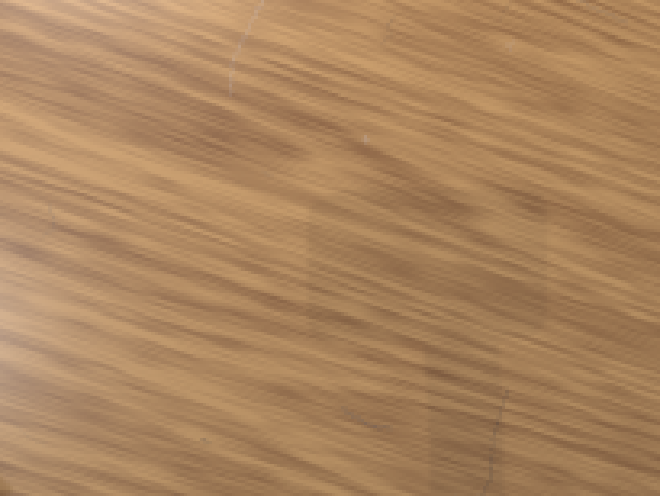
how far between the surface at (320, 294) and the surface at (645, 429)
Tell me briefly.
From the surface at (320, 294) to the surface at (645, 429) it is 4.3 in.
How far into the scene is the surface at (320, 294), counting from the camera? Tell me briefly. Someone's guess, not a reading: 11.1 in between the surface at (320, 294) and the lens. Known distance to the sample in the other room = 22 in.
The surface at (320, 294) has a depth from the camera of 11.2 in.
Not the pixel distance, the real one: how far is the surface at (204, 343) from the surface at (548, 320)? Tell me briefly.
Between the surface at (204, 343) and the surface at (548, 320), the distance is 4.1 in.
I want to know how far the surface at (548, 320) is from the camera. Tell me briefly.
The range from the camera to the surface at (548, 320) is 11.9 in.
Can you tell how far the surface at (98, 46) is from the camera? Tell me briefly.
The camera sees the surface at (98, 46) at a depth of 10.7 in.
